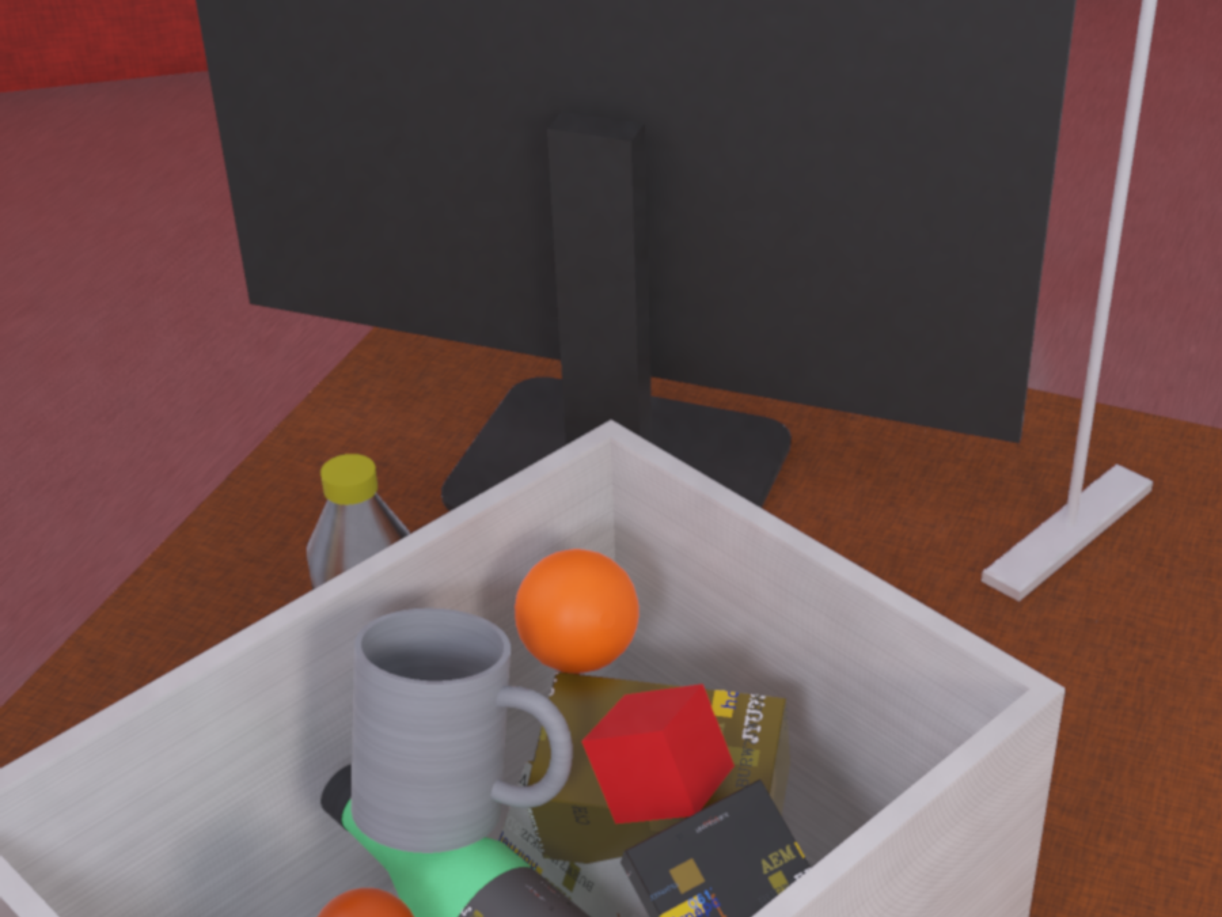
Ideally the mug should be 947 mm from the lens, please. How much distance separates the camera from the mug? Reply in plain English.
That's 849 mm.

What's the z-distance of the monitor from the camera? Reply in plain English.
Somewhere near 1193 mm.

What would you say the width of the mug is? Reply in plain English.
Looks like 99 mm.

